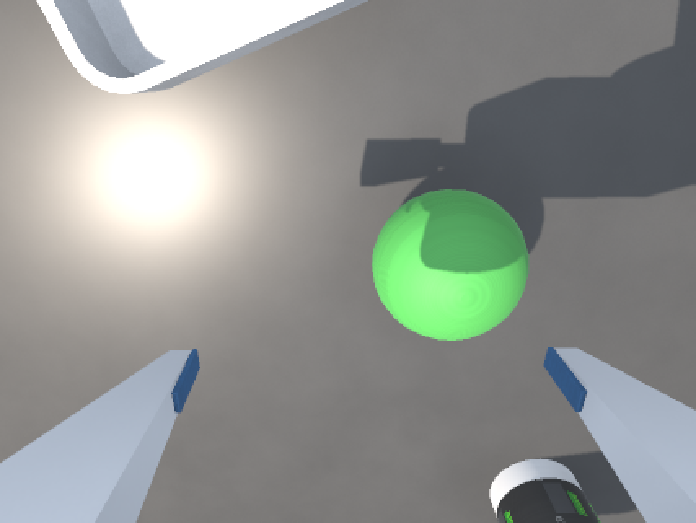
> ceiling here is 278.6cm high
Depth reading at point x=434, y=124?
Approximately 21.8cm
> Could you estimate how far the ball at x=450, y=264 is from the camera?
Approximately 17.5cm
